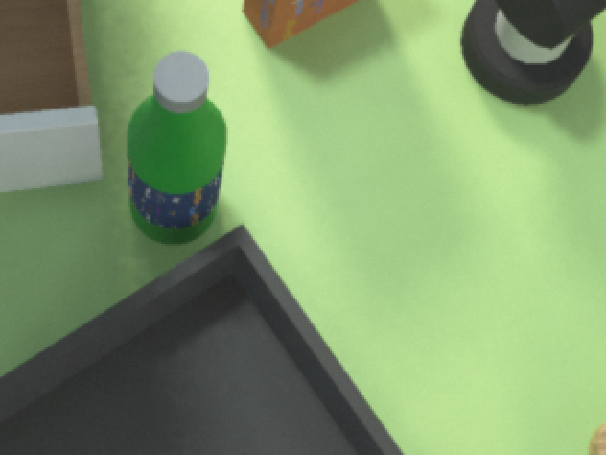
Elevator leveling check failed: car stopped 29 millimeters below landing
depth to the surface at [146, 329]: 982 millimeters
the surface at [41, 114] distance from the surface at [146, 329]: 172 millimeters
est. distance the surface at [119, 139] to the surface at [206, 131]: 187 millimeters
